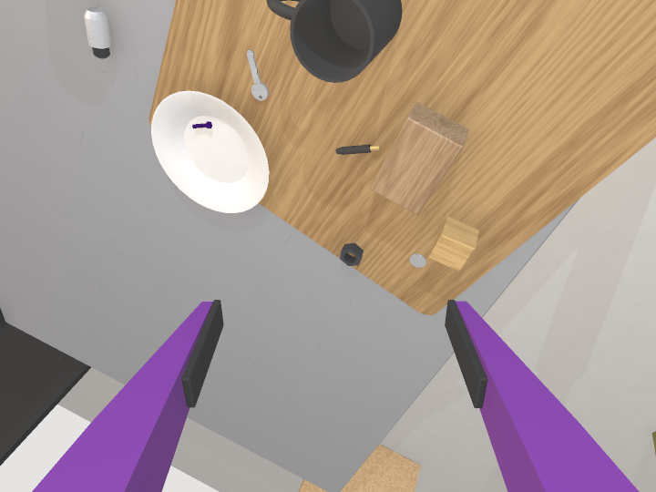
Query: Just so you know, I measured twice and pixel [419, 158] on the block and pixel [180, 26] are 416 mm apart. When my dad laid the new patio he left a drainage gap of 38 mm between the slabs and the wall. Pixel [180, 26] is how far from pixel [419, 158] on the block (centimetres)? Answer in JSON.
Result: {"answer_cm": 41.6}
